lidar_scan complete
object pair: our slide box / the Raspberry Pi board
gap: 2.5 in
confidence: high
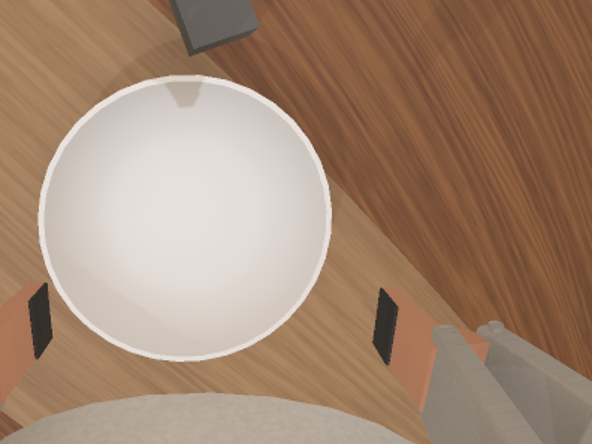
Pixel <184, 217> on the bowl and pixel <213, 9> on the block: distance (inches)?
Looks like 4.4 in.
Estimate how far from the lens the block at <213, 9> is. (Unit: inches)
The camera is 8.5 in from the block at <213, 9>.
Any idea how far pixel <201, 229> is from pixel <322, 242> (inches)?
Close to 2.6 in.
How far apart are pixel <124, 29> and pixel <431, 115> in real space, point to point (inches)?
They're about 7.5 in apart.
